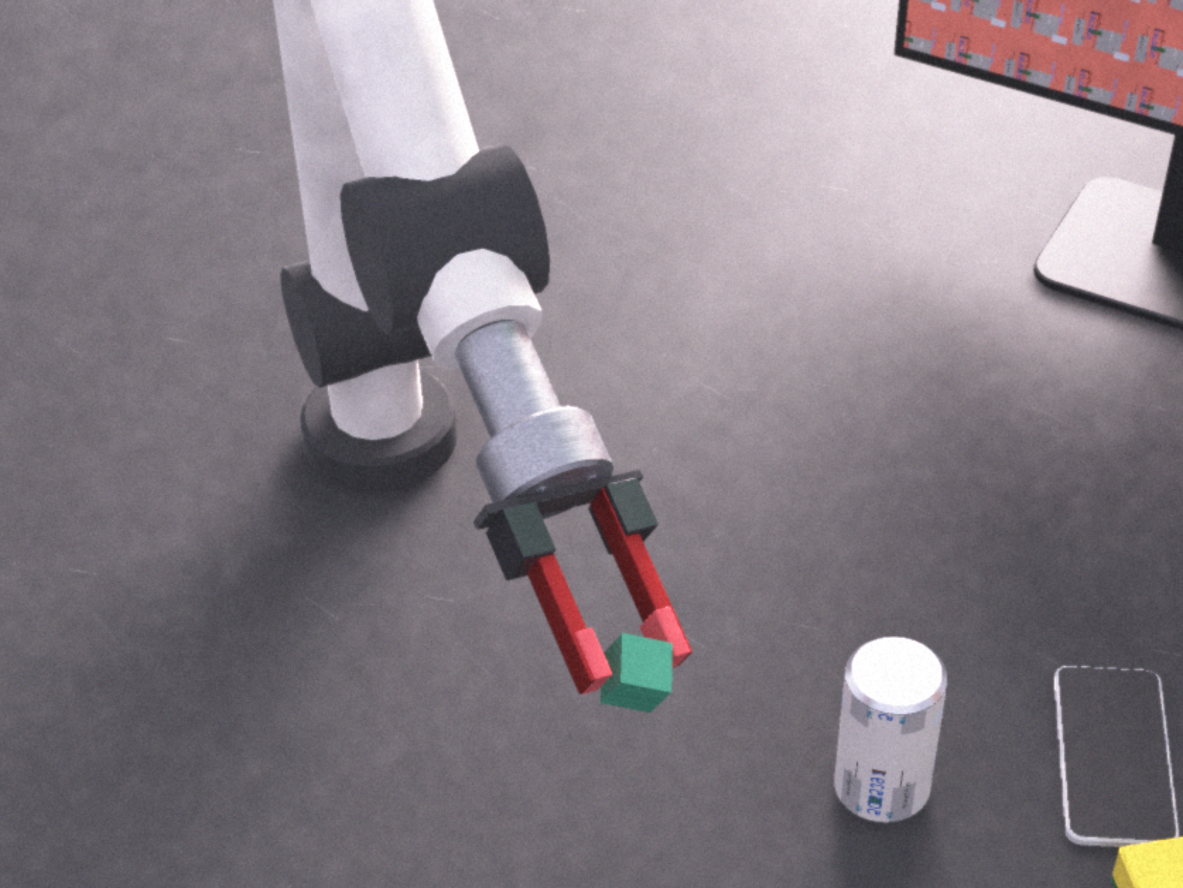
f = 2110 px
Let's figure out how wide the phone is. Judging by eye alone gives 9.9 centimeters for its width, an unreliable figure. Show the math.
Distance ≈ 146.7 cm
Endpoints: (1061, 758), (1168, 751)
Apparent span = √((1168 − 1061)² + (758 − 751)²) = 107 px
Physical span = distance × apparent span / focal length = 146.7 × 107 / 2110 = 7.4 cm
